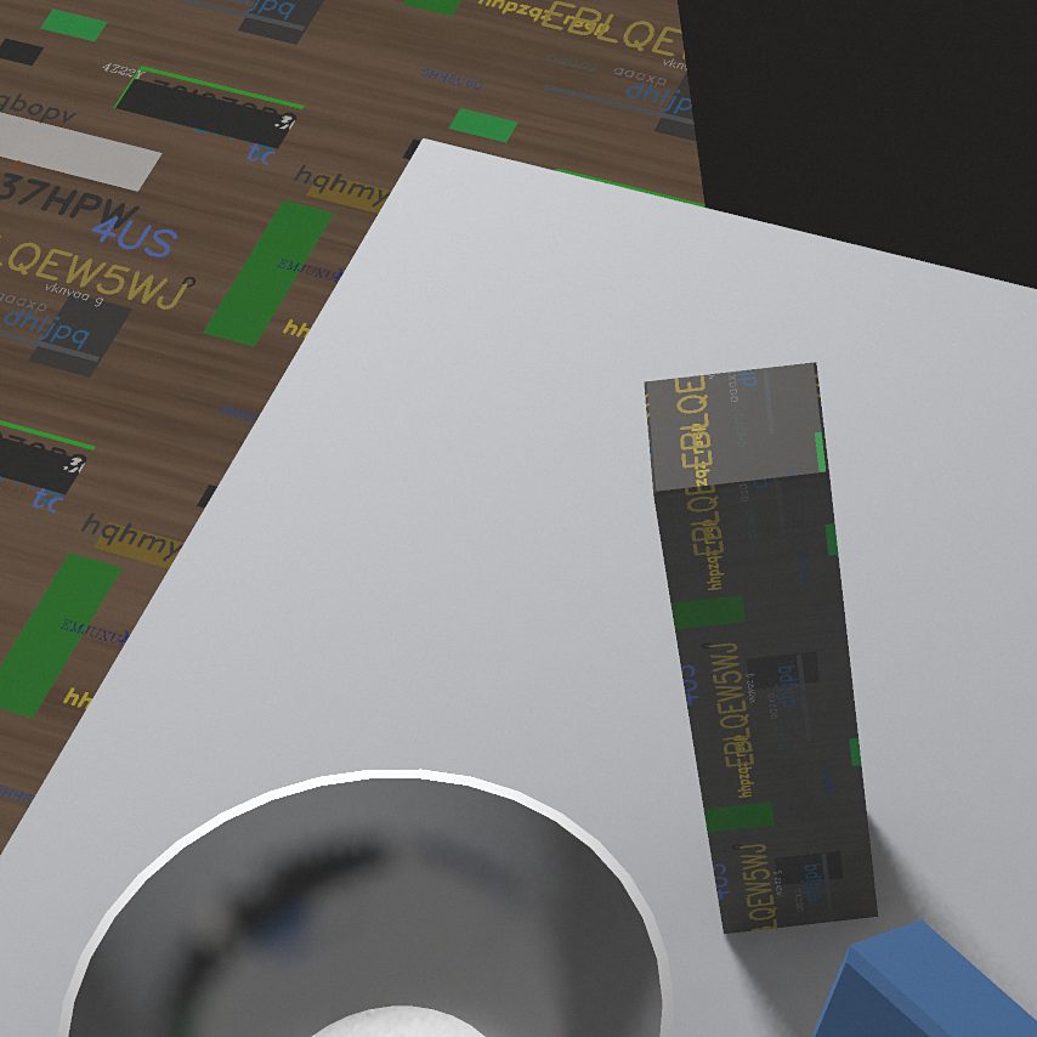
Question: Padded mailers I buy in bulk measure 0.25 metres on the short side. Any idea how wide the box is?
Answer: About 0.043 metres.

